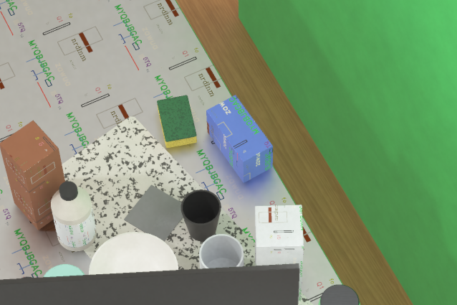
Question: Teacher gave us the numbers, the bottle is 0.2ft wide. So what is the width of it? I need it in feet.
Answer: 0.2ft

